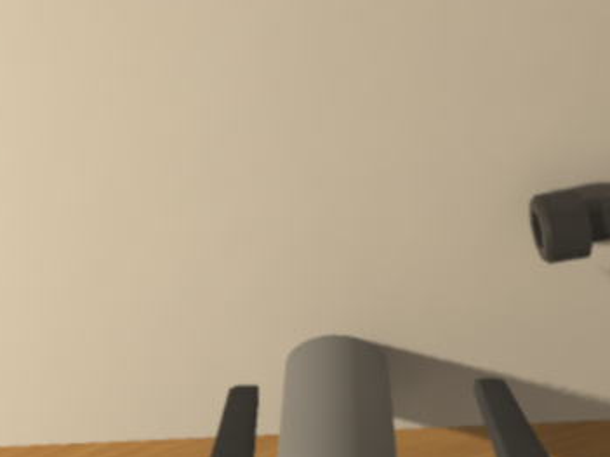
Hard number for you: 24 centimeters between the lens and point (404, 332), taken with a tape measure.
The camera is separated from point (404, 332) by 24 centimeters.
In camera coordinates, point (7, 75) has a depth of 17.2 centimeters.
